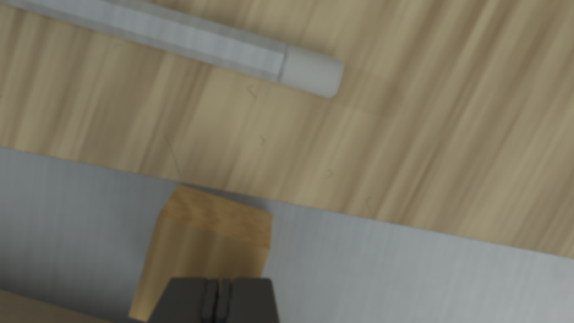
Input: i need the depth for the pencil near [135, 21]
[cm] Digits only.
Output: 13.4
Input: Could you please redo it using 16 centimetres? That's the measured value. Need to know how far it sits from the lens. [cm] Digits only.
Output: 16
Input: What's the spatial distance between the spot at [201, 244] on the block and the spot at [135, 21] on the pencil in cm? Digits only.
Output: 6.3
